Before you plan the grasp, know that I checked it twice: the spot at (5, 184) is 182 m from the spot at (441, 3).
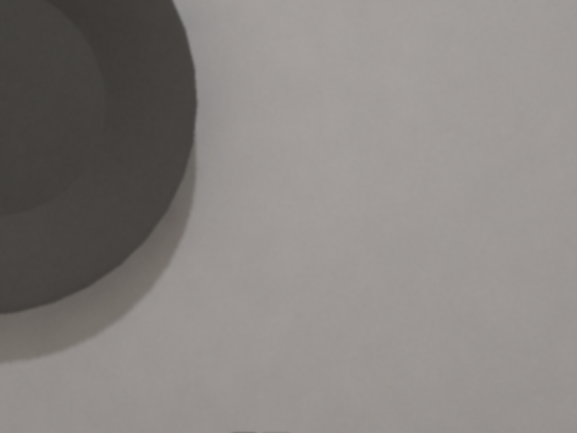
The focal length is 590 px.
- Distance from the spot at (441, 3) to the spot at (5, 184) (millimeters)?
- About 182 mm, going by the photo. Is 182 m a typo?
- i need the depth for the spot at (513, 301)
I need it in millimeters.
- 260 mm
